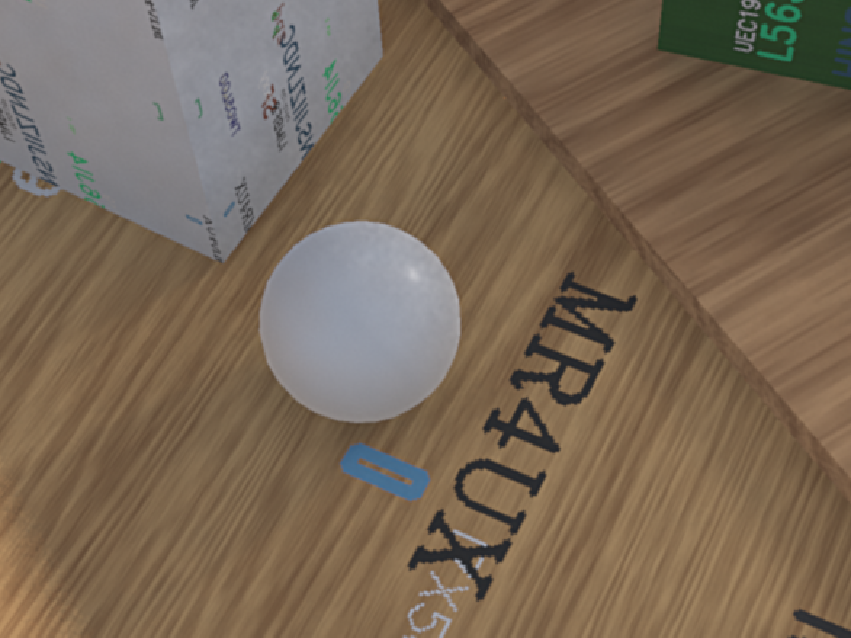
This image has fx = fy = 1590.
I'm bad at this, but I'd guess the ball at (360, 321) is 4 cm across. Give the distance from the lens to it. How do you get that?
Real span ≈ 3.8 cm
Edge pixels: (260, 321), (459, 321)
Apparent span = 459 - 260 = 199 px
Distance from the camera = focal length · real span / apparent span = 1590 · 3.8 / 199 = 30.4 cm
